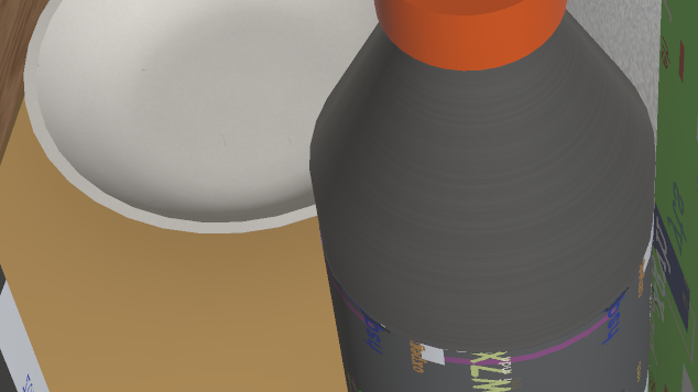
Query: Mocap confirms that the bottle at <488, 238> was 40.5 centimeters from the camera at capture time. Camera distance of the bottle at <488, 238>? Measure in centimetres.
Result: The depth is 40.5 centimeters.
